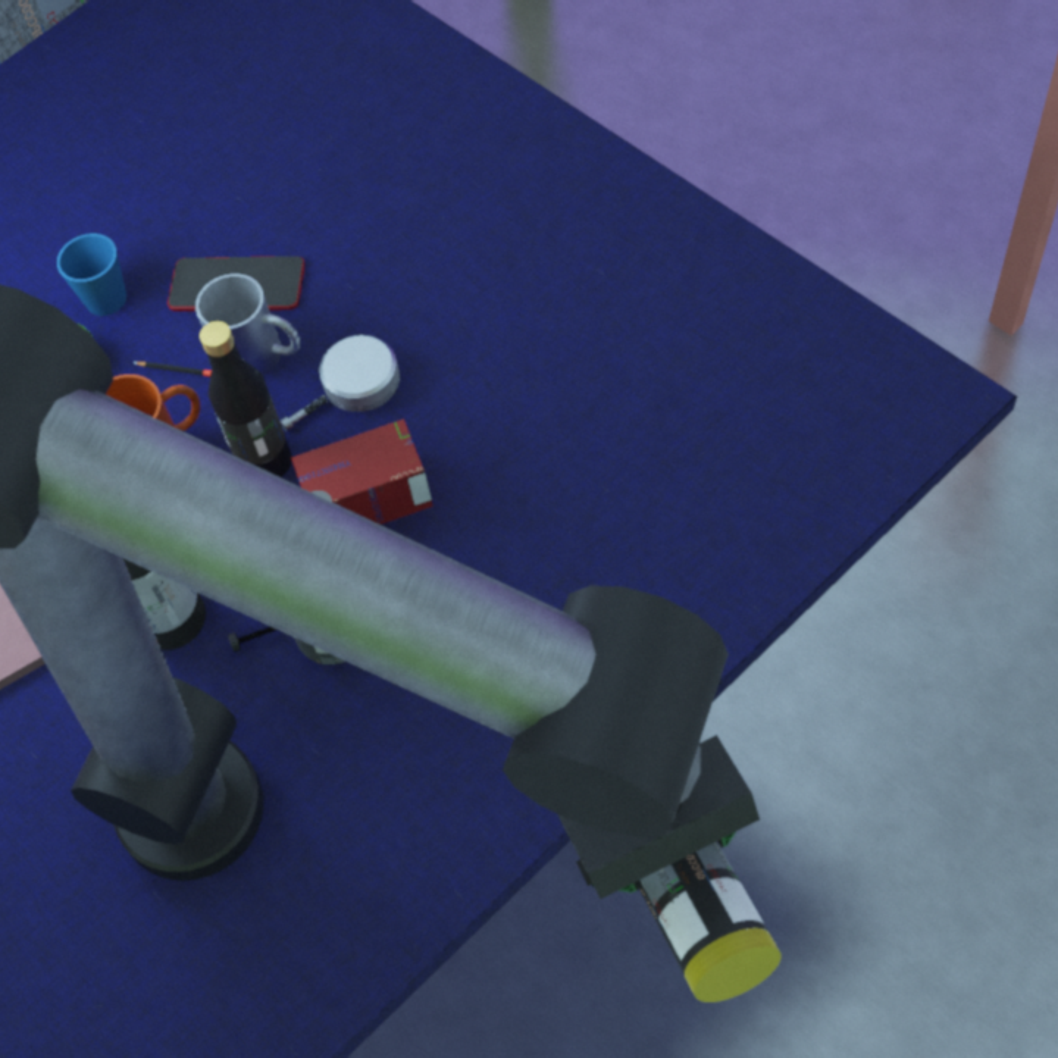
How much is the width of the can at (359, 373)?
Around 8 centimeters.
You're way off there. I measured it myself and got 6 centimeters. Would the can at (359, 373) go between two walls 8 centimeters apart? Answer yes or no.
Yes.
